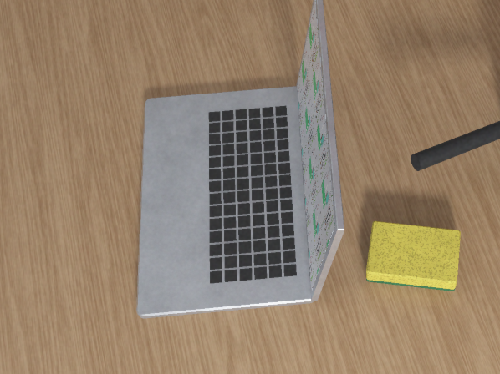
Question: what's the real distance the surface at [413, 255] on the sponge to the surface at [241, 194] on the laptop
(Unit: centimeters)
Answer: 25 cm

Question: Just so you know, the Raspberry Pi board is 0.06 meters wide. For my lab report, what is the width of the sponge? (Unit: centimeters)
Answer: 7.8 cm

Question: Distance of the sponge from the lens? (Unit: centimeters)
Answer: 100.9 cm

